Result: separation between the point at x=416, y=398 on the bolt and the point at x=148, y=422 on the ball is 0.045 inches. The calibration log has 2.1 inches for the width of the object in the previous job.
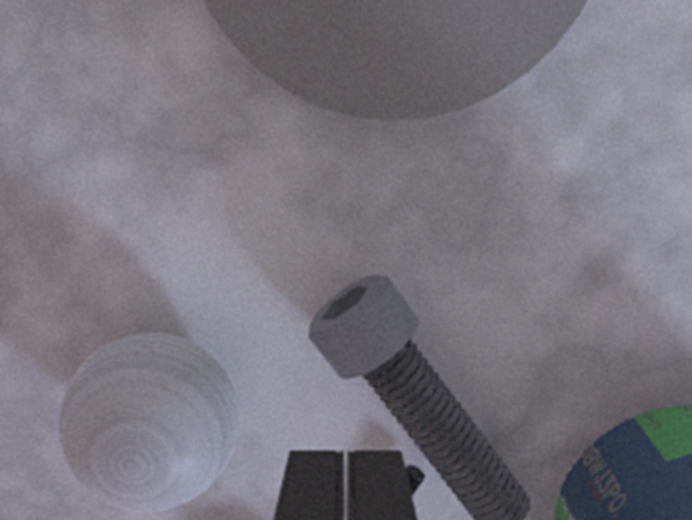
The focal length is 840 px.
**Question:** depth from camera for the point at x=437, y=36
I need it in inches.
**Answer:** Approximately 7.7 inches.

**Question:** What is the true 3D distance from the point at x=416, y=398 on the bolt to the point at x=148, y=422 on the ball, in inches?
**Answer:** 0.045 inches can't be right. It looks like about 2.6 inches.

